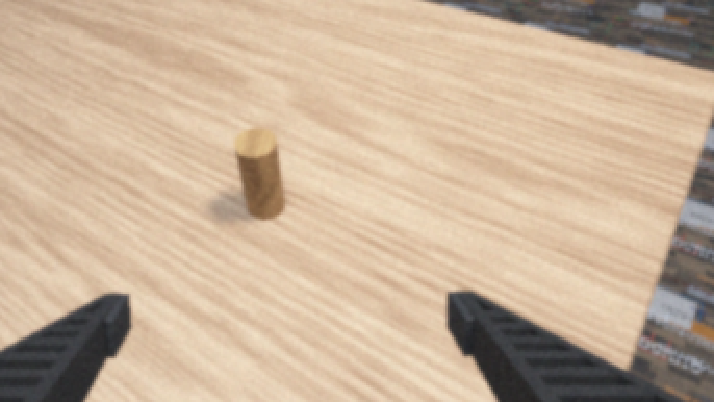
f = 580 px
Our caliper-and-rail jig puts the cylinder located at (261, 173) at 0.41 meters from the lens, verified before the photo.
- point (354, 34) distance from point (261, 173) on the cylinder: 0.272 meters
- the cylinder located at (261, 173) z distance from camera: 0.41 meters
